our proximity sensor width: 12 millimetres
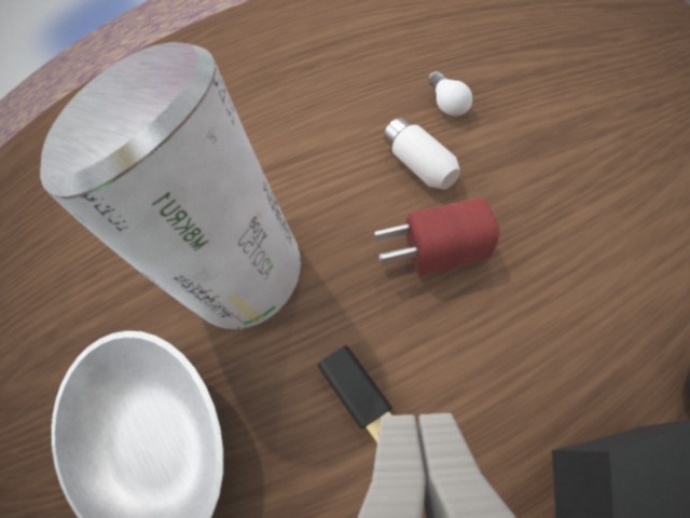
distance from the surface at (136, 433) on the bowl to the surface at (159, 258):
115 millimetres.
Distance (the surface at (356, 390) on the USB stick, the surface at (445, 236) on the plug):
78 millimetres.
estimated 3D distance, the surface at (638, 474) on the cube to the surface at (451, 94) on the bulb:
226 millimetres.
